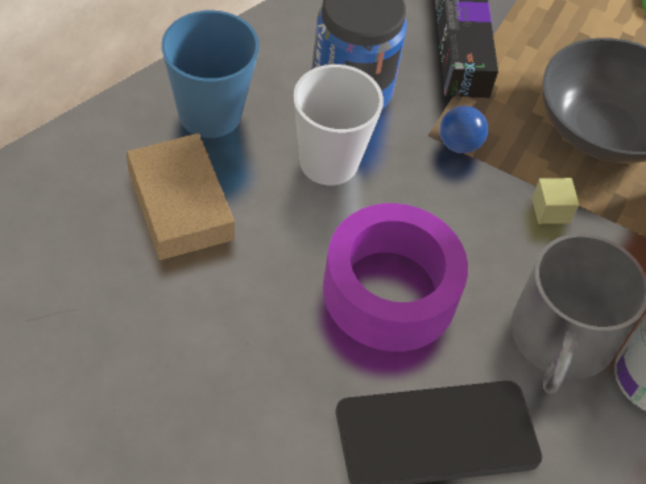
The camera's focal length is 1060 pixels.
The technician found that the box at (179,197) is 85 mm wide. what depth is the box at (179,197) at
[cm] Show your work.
Real size = 8.5 cm, as given
Edges: (141, 209), (218, 182)
Apparent size = sqrt((218 - 141)^2 + (209 - 182)^2) = 82 px
Distance = focal length * real size / apparent size = 1060 * 8.5 / 82 = 109.9 cm
